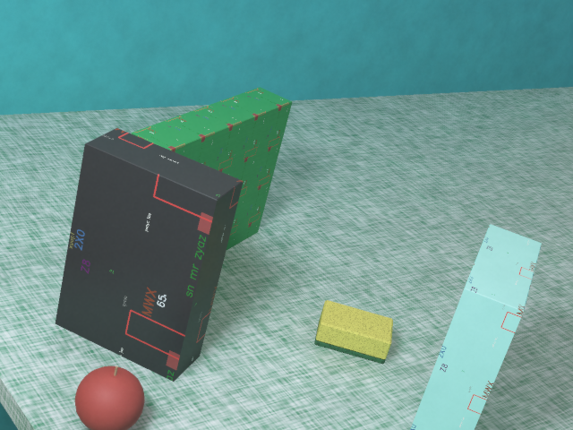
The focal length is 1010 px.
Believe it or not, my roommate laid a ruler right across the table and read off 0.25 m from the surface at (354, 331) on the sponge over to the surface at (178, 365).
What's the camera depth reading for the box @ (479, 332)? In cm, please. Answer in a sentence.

Relative to the camera, the box @ (479, 332) sits at a depth of 105.9 centimeters.

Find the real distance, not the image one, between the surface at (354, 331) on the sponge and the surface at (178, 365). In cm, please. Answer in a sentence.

The vector from the surface at (354, 331) on the sponge to the surface at (178, 365) has a length of 25 centimeters.

